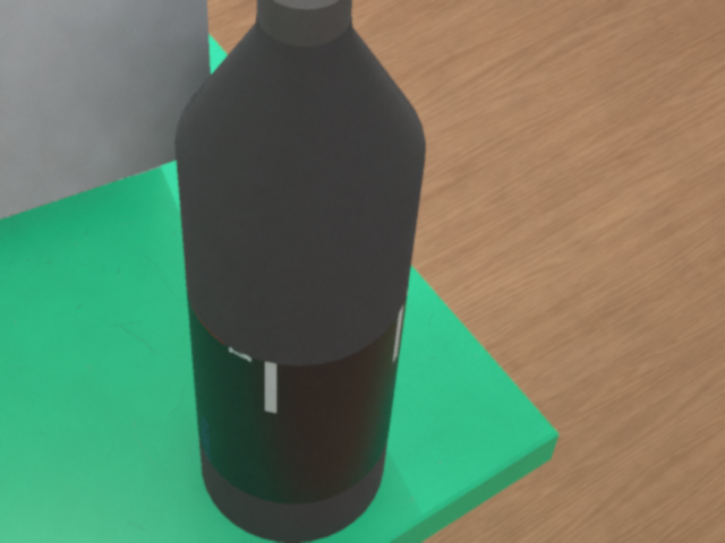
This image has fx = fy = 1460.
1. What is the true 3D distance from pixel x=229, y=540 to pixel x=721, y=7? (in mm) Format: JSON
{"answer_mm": 1562}
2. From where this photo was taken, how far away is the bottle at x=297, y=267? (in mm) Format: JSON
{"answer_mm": 497}
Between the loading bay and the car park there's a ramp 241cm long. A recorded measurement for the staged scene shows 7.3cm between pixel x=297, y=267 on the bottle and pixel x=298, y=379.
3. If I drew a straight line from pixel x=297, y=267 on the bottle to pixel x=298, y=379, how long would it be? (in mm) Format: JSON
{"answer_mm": 73}
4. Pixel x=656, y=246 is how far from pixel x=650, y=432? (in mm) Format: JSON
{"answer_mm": 266}
